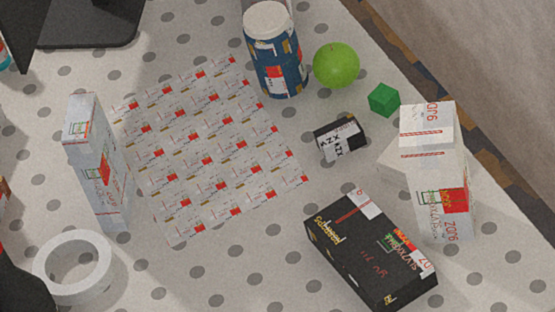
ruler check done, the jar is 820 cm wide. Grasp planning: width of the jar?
That 820 cm doesn't fit this picture. I'd estimate 7 cm.
